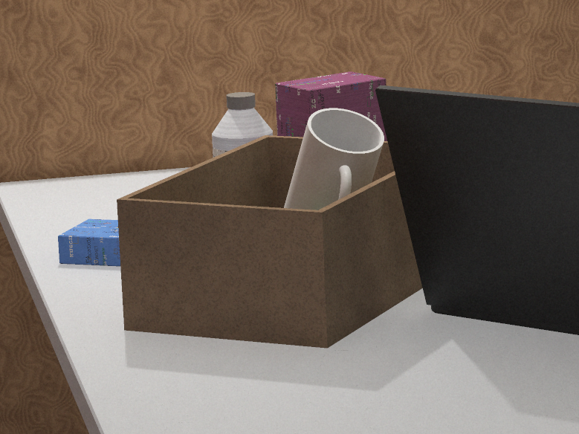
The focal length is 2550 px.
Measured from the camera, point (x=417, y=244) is 2.27 m away.
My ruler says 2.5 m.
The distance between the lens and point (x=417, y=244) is 2.5 m.
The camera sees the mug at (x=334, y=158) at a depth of 2.58 m.
